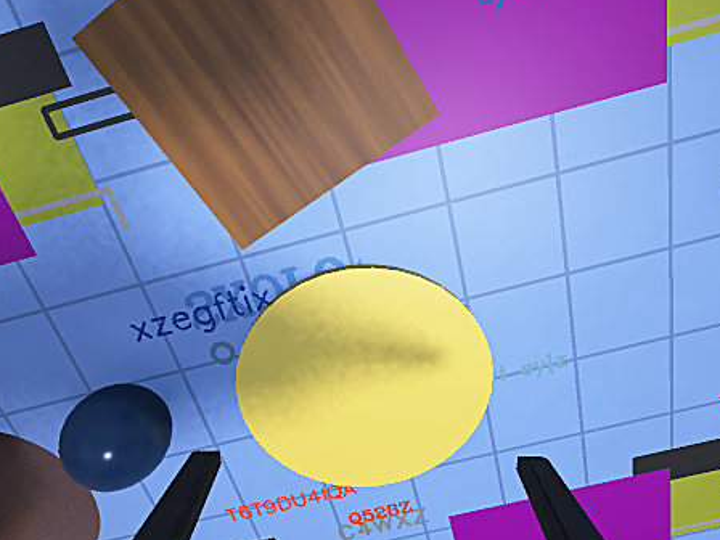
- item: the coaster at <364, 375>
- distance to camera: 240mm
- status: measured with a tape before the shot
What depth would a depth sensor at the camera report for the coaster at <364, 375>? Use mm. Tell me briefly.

The stated value is 240mm.

